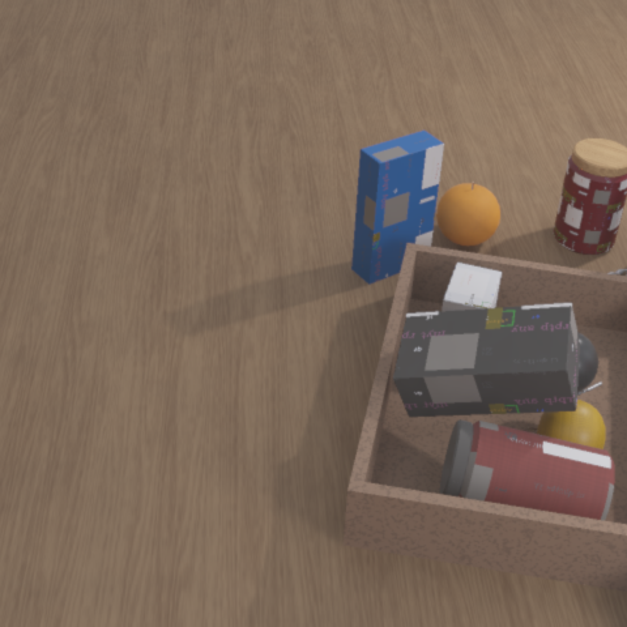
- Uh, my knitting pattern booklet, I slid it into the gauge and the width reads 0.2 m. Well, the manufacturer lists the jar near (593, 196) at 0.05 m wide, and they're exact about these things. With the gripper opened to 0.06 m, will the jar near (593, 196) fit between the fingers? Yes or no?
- yes
